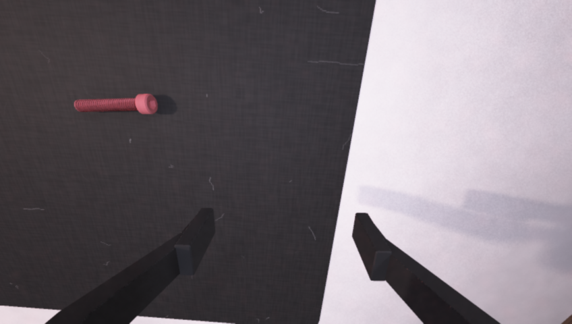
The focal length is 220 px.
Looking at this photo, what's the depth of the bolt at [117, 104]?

I'd estimate 6.7 in.

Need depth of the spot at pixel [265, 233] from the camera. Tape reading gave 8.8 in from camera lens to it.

Based on your figure, 8.8 in.

